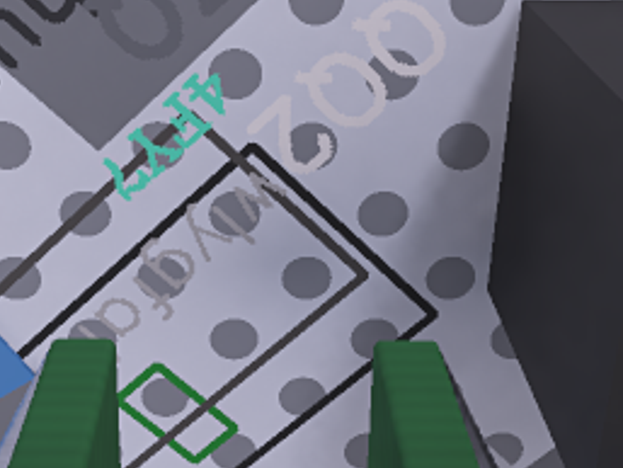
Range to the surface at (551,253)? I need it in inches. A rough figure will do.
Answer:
approx. 5 inches
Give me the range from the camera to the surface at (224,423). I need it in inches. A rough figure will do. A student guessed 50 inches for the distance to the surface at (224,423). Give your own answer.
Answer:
approx. 6 inches
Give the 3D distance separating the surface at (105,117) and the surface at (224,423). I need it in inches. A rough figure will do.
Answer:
approx. 2 inches
